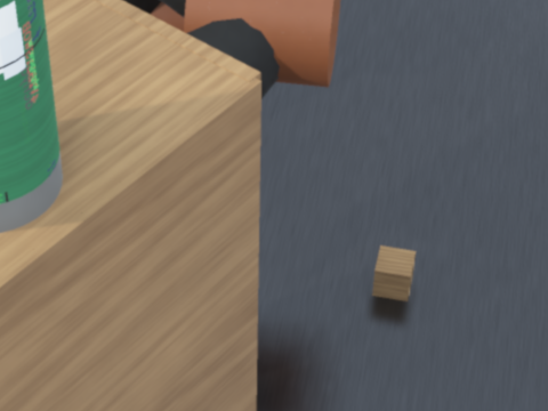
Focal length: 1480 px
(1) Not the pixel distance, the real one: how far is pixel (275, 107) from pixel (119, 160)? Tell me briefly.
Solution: ~828 mm
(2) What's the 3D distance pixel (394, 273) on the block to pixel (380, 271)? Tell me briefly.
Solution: roughly 11 mm
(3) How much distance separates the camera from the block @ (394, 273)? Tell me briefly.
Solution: The depth is 1221 mm.
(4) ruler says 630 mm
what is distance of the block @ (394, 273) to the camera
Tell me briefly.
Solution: That's 630 mm.
